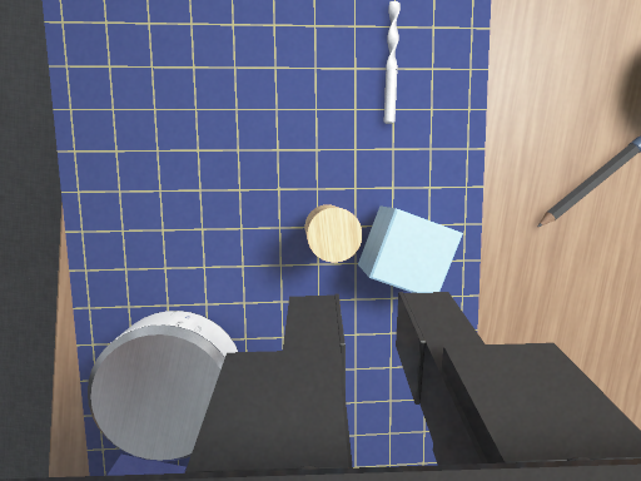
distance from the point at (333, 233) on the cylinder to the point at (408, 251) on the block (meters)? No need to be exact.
0.04 m.

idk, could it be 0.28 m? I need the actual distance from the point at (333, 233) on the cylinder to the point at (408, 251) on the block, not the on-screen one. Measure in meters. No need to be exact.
0.04 m.

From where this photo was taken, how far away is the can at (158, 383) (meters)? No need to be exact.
0.22 m.

